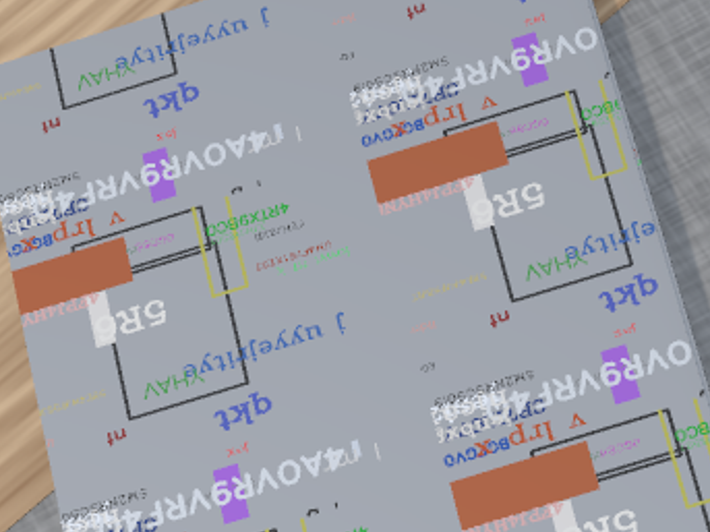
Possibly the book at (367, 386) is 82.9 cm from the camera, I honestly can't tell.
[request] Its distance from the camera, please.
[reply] Roughly 101.5 cm
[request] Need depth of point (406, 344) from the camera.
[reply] Roughly 101.9 cm
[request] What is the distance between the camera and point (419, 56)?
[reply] Roughly 105.9 cm
